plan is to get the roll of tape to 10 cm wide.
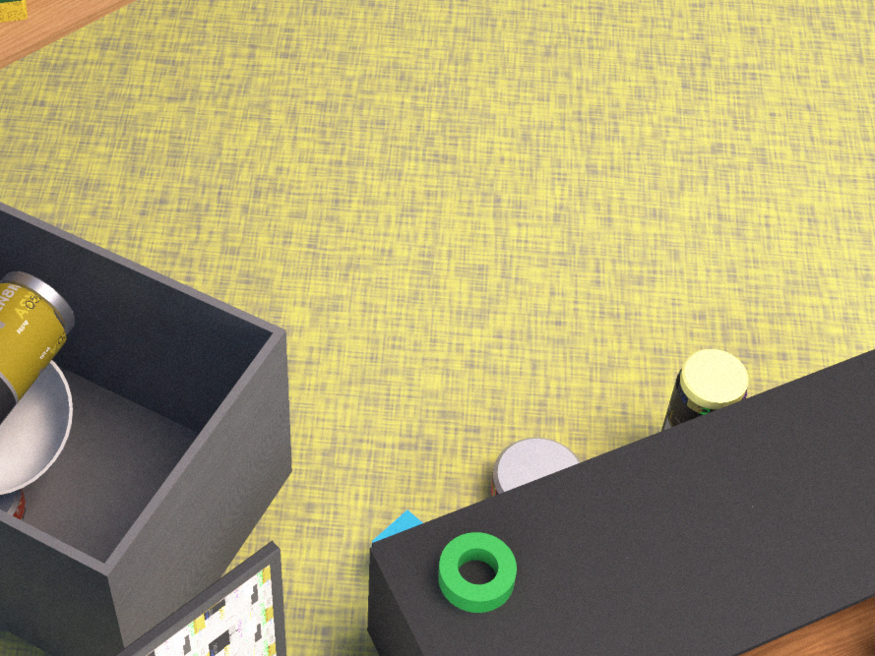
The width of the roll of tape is 6 cm.
